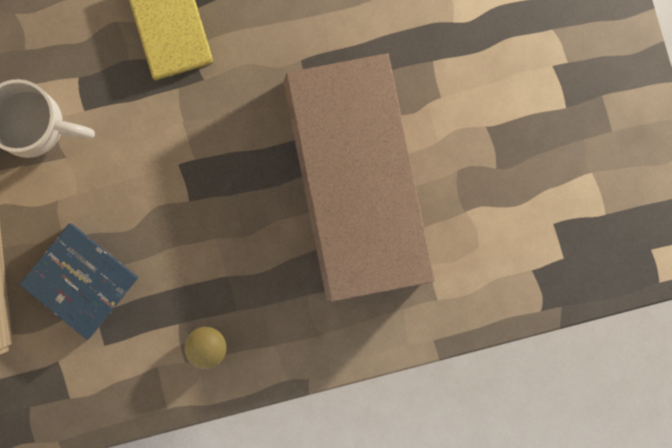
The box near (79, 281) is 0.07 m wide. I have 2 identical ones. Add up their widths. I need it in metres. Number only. 0.14
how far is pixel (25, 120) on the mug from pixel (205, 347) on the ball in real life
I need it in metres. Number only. 0.24
